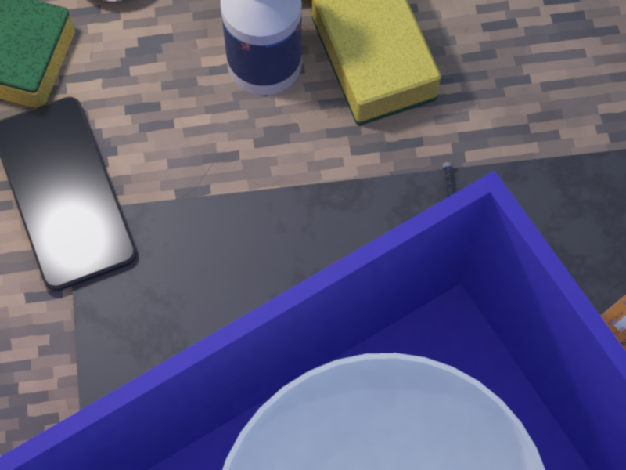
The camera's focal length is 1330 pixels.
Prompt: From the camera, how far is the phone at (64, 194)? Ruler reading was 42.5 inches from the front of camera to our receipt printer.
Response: That's 38.9 inches.

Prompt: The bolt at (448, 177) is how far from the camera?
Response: About 39.2 inches from the camera.

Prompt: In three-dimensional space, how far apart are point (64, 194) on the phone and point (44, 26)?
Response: It comes to 5.2 inches.

